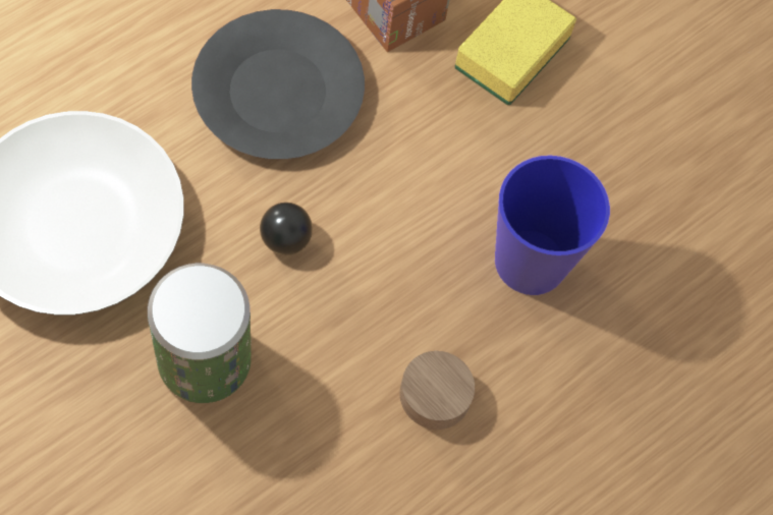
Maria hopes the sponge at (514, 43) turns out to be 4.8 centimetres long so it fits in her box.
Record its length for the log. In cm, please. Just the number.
9.8
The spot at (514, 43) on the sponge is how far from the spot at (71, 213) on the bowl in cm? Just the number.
40.1
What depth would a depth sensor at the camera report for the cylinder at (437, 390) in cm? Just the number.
109.1
